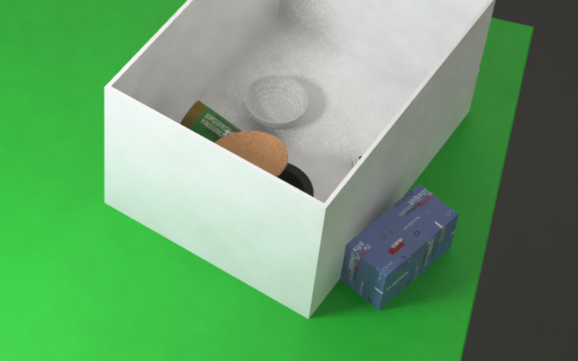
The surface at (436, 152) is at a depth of 244 centimeters.
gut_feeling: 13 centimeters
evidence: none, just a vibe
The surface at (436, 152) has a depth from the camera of 244 centimeters.
